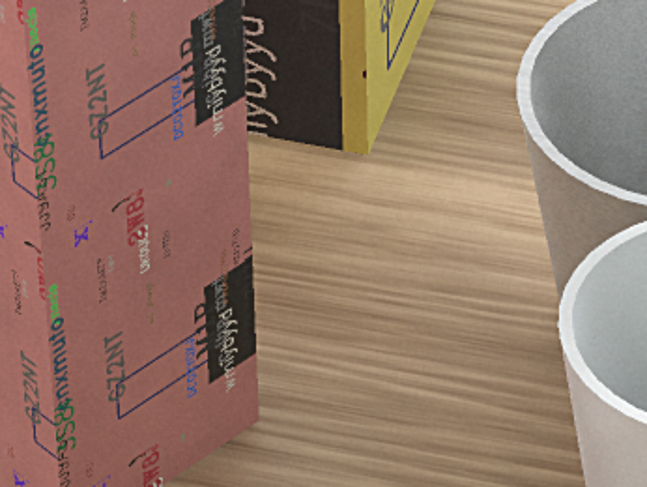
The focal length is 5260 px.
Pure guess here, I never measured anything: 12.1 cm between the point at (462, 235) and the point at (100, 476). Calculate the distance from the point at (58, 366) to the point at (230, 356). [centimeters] 6.1 cm
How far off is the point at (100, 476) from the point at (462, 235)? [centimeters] 13.3 cm
